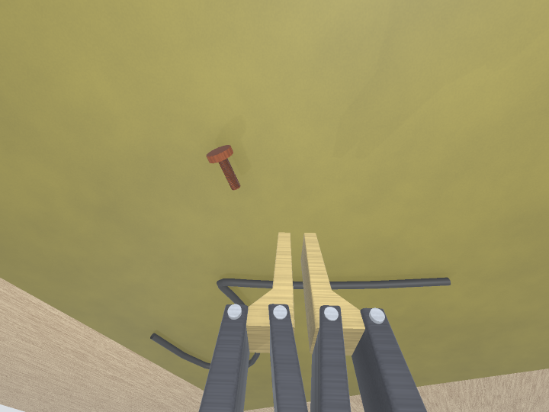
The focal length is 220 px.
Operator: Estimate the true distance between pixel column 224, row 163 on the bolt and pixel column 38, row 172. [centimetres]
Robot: About 12.2 cm
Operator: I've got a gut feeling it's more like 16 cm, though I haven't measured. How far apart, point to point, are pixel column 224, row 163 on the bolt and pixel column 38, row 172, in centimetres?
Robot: About 12.2 cm
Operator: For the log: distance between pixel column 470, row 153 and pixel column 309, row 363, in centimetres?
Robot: About 28.2 cm
